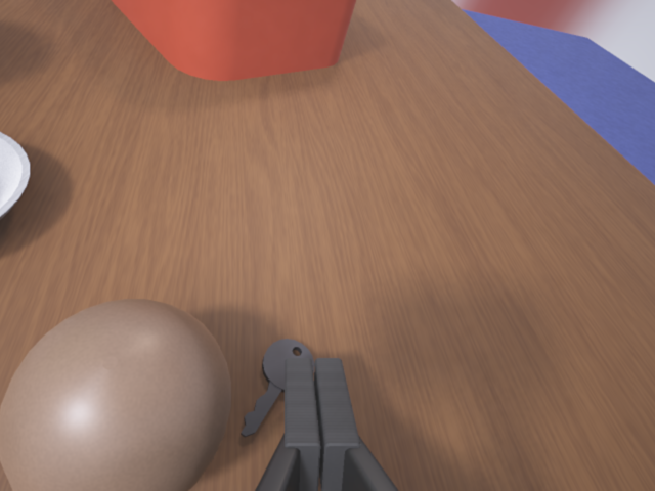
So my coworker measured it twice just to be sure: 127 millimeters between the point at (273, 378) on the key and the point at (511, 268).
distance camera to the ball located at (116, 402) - 55 millimeters
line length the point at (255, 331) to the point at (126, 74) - 176 millimeters
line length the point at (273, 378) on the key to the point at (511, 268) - 127 millimeters
